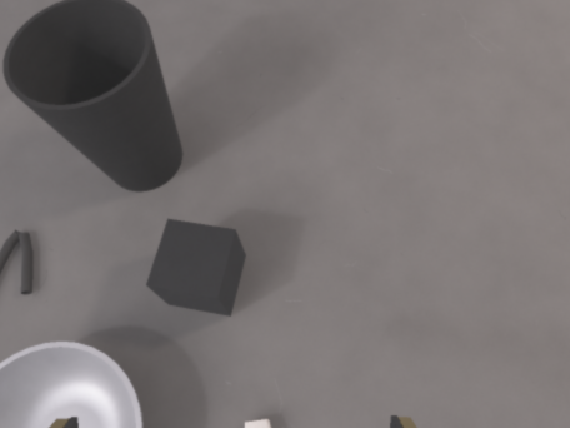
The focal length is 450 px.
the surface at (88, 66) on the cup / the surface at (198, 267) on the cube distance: 15.1 cm.
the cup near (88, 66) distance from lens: 29.6 cm.
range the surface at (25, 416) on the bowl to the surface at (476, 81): 38 cm.
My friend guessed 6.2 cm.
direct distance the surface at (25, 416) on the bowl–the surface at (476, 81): 38 cm.
